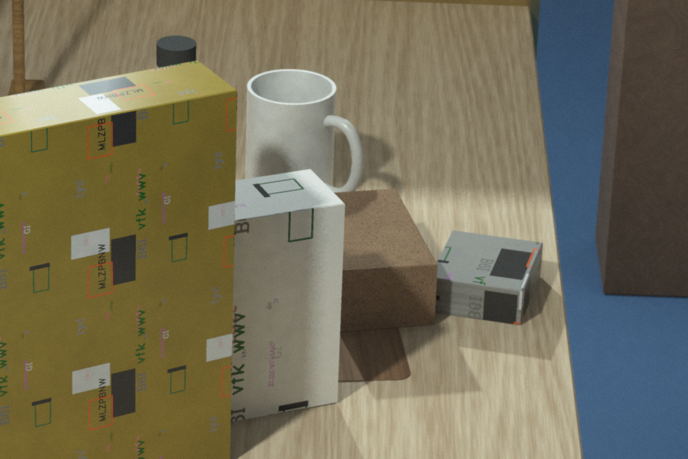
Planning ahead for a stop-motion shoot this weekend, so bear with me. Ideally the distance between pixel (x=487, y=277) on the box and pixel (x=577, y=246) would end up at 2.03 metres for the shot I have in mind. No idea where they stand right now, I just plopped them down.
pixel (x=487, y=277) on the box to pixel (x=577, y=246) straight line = 1.78 metres
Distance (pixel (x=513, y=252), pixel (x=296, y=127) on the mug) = 0.21 metres
